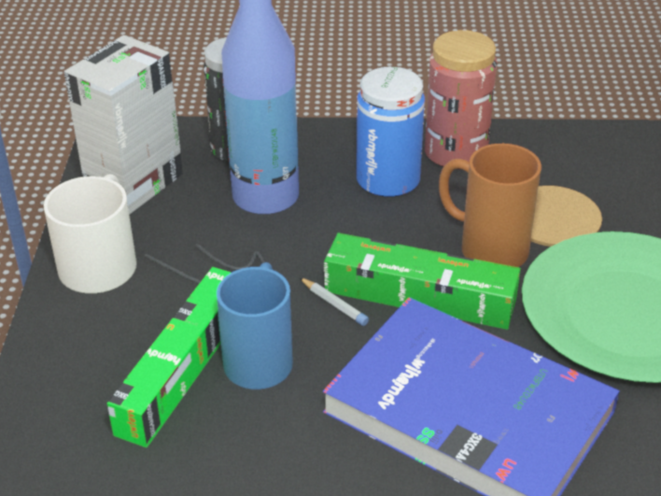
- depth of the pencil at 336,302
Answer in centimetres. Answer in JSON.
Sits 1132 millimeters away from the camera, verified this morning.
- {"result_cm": 113.2}
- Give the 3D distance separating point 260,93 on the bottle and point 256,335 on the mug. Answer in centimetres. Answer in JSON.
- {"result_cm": 27.7}
